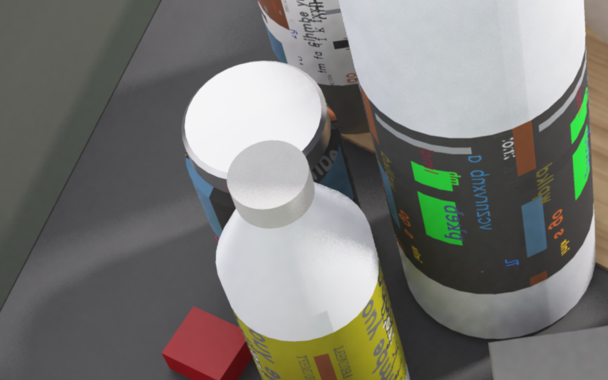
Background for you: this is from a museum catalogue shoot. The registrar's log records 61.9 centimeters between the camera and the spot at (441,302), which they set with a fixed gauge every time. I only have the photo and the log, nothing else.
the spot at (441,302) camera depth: 61.9 centimeters
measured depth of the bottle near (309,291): 52.5 centimeters
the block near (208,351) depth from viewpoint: 63.5 centimeters
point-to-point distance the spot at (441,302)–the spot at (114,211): 16 centimeters
